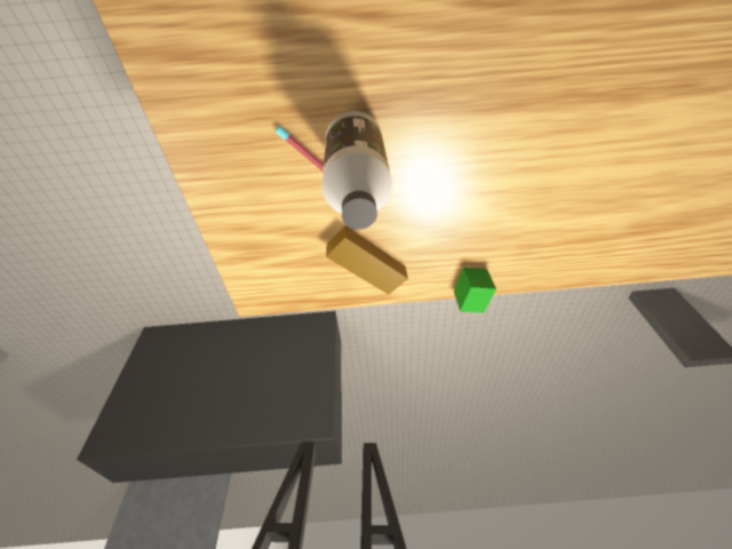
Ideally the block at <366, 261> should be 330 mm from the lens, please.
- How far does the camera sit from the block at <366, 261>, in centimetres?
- Roughly 49.5 cm.
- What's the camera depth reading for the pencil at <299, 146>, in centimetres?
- Roughly 40.3 cm.
